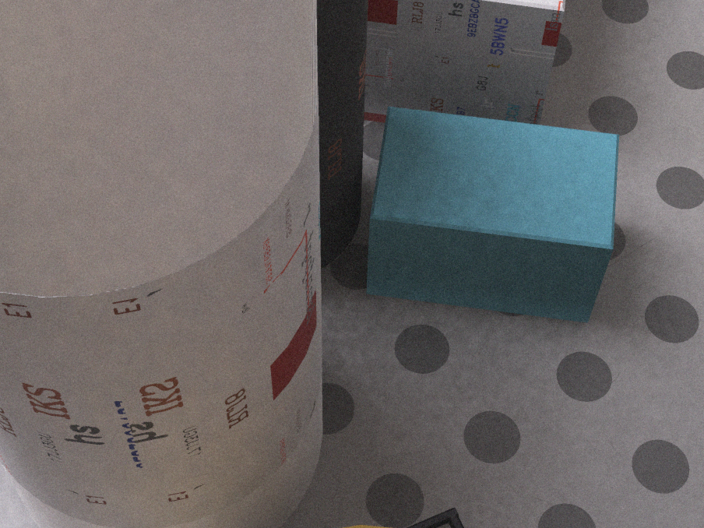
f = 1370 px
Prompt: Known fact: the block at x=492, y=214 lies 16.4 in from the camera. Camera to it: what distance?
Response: 16.4 in.

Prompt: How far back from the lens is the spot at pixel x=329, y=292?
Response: ~18 in.

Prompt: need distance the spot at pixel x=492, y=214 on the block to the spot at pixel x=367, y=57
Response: ~3.2 in.

